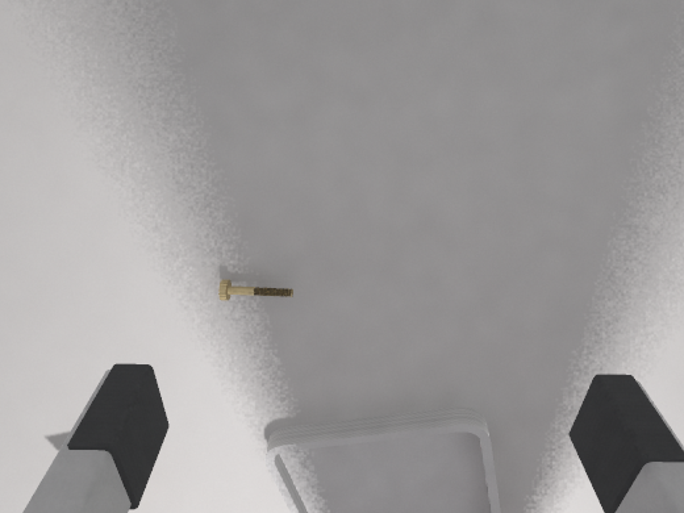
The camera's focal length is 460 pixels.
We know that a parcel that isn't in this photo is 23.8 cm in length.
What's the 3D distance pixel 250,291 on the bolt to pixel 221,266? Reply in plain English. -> That's roughly 1.7 cm.
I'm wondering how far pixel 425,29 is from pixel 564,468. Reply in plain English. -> It comes to 24.9 cm.
